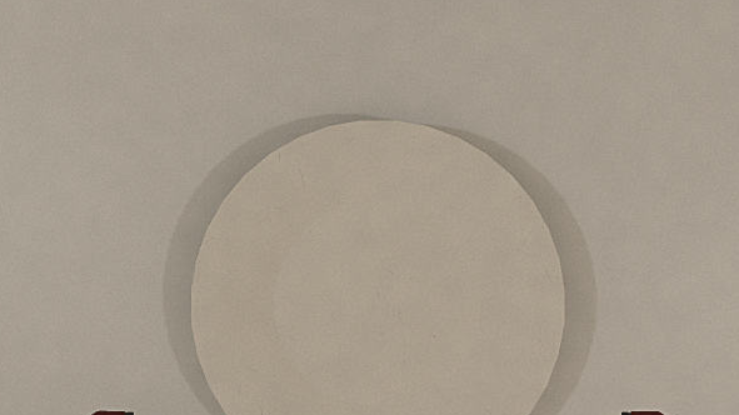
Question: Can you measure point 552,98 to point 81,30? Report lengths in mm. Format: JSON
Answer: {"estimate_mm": 314}

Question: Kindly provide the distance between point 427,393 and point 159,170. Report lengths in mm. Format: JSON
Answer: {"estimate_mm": 233}

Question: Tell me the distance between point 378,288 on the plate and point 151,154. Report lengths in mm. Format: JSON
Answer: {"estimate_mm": 175}

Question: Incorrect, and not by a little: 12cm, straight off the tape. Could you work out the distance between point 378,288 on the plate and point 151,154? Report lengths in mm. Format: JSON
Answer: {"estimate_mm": 120}

